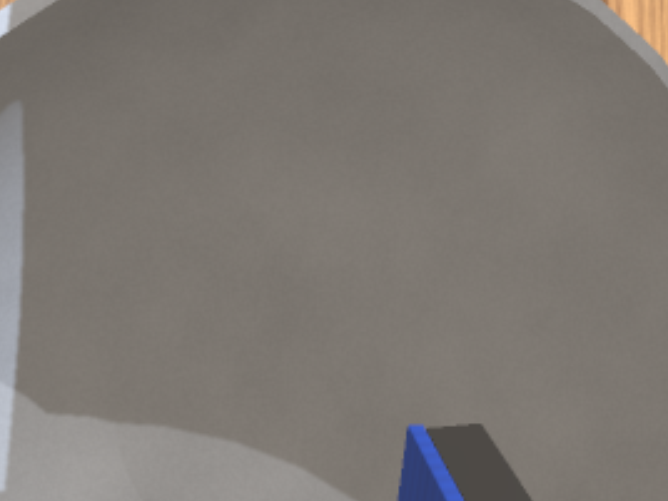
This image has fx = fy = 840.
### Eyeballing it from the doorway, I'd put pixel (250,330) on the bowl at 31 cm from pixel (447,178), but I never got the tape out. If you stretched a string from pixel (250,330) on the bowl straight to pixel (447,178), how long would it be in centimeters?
4.7 cm.

